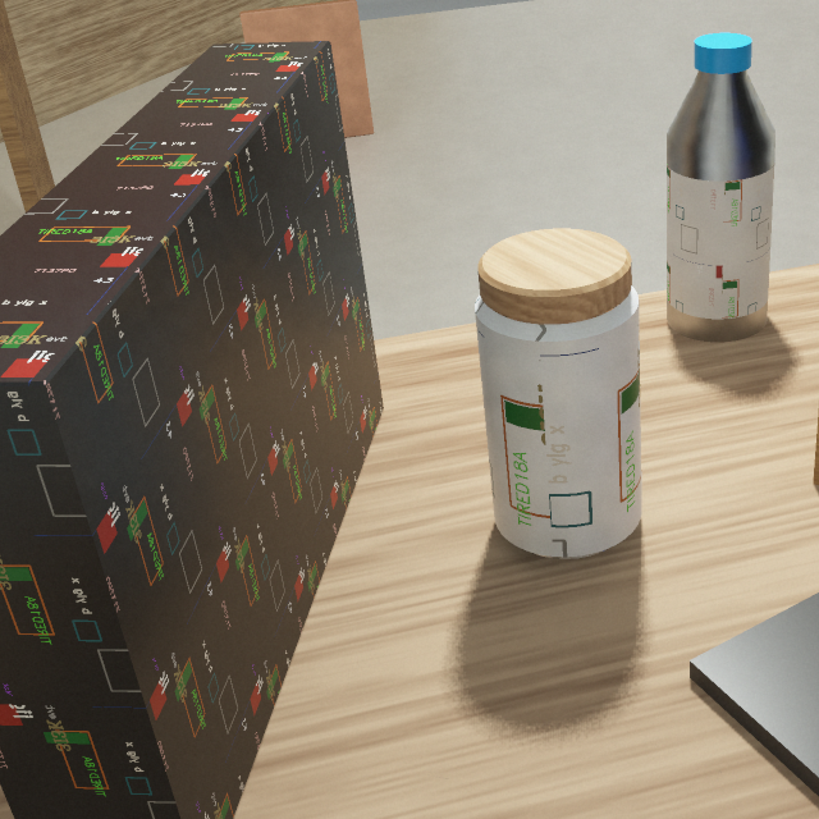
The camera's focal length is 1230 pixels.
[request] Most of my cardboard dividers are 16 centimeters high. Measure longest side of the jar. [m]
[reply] 0.141 m.
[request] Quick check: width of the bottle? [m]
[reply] 0.057 m.
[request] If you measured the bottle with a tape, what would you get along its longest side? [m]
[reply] 0.168 m.
